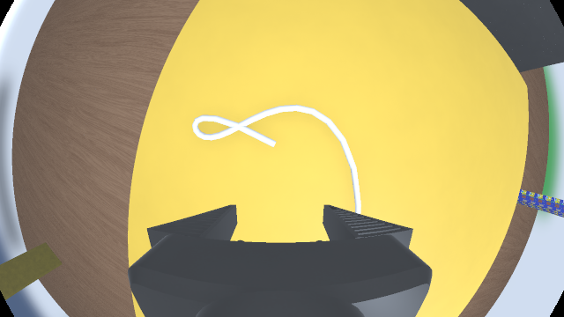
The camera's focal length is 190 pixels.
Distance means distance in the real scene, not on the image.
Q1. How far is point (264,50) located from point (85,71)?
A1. 174.4 centimeters

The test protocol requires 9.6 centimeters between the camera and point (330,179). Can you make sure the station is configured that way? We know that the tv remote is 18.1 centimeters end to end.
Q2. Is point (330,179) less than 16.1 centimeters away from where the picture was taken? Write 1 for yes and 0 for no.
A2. 0

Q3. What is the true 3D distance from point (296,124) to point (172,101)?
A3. 13.7 centimeters

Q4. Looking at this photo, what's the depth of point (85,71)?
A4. 83.6 centimeters

